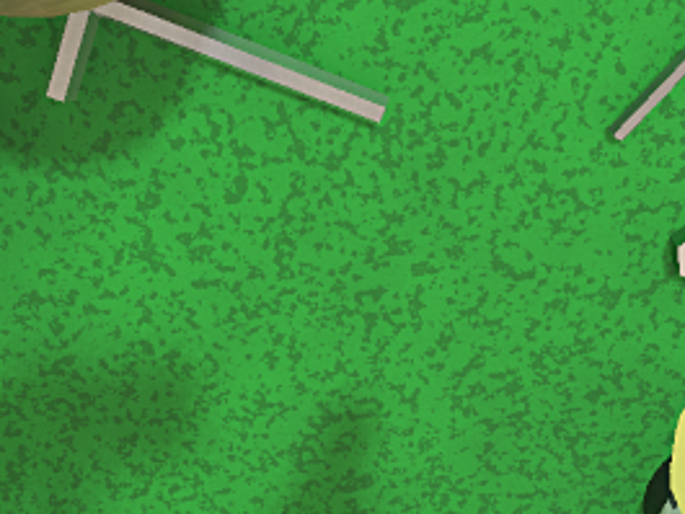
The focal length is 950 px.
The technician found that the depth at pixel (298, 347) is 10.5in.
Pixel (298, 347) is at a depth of 10.5in.
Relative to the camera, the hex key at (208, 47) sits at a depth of 8.7in.
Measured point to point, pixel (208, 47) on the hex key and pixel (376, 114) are 1.7in apart.
